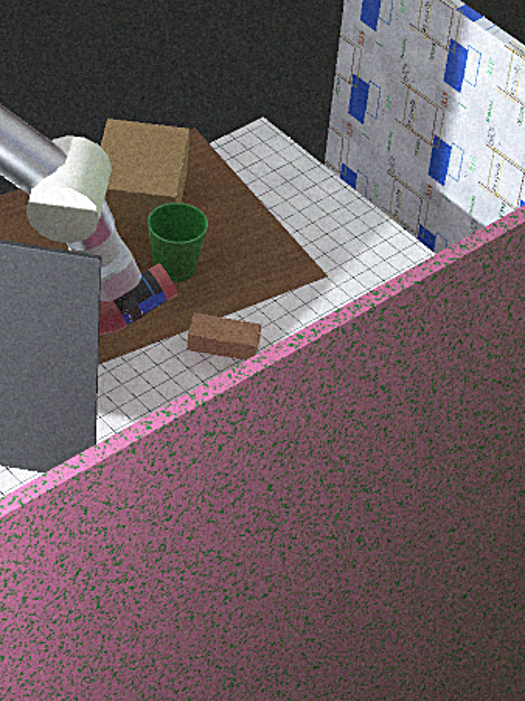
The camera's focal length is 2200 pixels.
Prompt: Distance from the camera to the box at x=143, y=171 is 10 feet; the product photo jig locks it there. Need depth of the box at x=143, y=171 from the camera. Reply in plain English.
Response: Relative to the camera, the box at x=143, y=171 sits at a depth of 10 feet.

